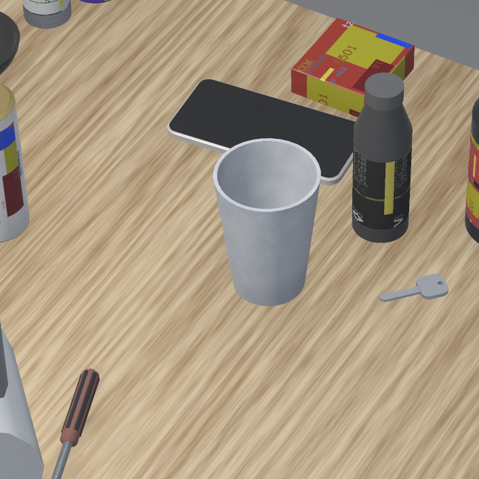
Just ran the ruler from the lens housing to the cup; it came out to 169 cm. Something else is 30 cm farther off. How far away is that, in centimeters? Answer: 199 cm
